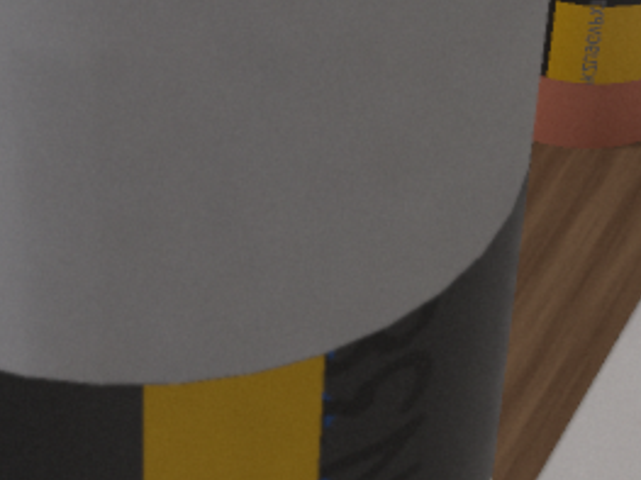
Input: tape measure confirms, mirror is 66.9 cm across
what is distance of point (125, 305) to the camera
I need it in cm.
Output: It's about 22.2 cm away.
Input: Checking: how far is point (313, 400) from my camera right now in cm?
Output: Estimated at 23.5 cm.
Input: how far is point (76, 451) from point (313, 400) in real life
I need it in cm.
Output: 2.1 cm
